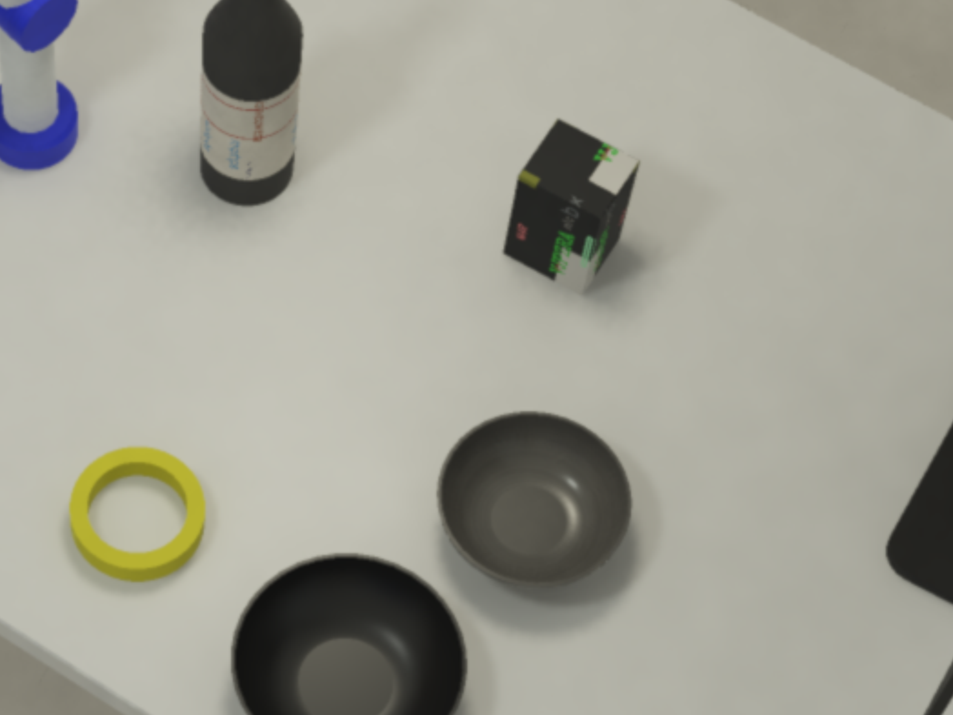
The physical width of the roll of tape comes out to 10 cm.
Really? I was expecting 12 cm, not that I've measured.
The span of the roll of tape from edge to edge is 10 cm.
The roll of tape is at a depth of 229 cm.
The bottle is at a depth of 225 cm.
